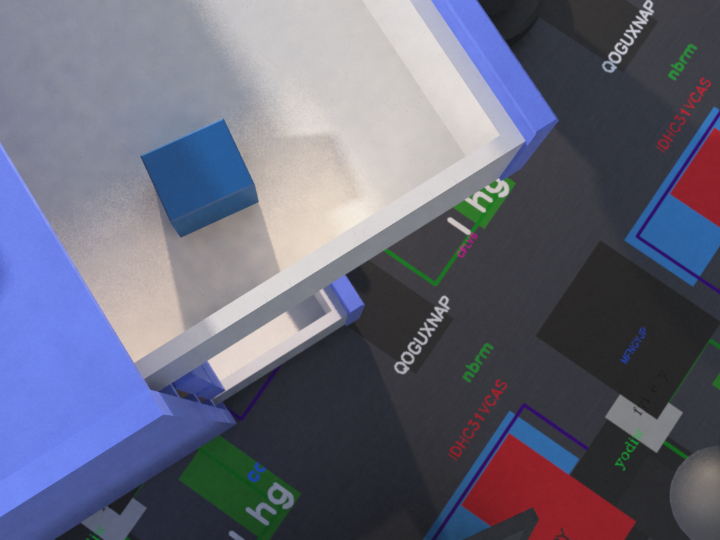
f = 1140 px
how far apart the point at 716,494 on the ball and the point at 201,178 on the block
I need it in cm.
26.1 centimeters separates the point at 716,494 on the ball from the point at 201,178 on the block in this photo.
26.1 centimeters.
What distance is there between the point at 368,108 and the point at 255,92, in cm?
4.8 centimeters.
